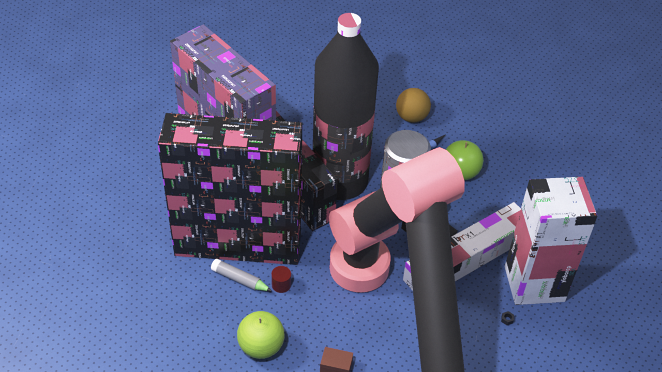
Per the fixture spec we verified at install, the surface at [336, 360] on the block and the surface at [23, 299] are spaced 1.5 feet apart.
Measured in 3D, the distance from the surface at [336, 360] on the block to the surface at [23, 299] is 1.5 feet.
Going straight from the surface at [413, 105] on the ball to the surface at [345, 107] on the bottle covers 0.8 feet.
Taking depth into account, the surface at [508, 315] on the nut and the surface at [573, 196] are 0.7 feet apart.
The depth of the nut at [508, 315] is 4.4 feet.
